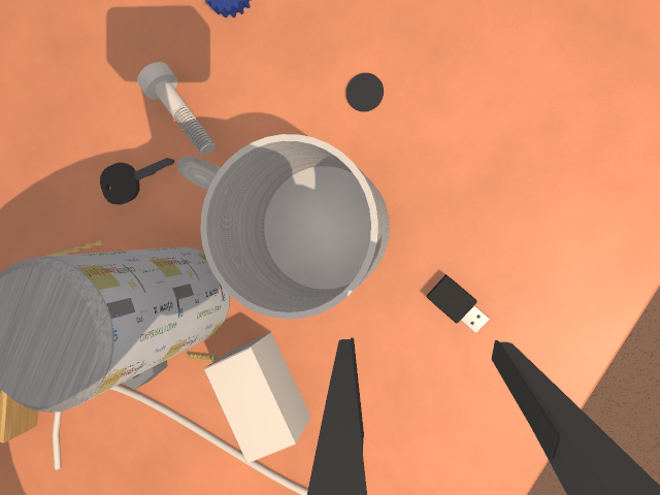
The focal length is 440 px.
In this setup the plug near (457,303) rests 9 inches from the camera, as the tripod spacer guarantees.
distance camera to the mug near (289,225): 9.8 inches
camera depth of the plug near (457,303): 9 inches
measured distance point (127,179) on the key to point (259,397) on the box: 6.1 inches
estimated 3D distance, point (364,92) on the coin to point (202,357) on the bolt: 7.1 inches
